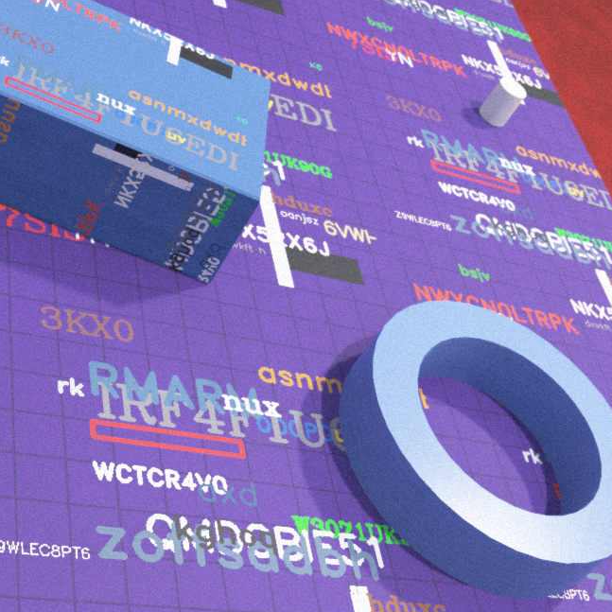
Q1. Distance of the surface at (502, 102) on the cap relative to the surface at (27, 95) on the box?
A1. ~29.6cm

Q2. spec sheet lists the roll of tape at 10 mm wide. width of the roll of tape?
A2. Roughly 10.5cm. The 10 mm figure must have the wrong number or unit.

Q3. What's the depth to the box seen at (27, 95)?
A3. ~36.2cm

